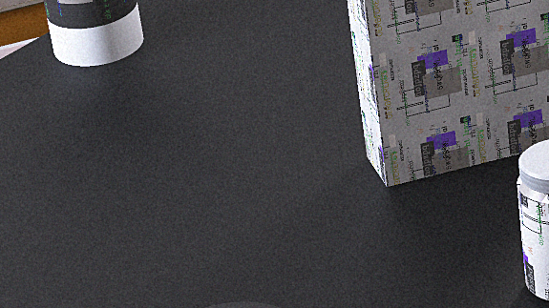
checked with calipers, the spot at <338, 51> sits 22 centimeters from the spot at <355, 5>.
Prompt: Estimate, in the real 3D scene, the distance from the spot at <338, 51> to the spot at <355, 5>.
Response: 22 centimeters

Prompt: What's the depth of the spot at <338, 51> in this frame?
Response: 160 centimeters

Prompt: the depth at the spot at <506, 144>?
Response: 143 centimeters

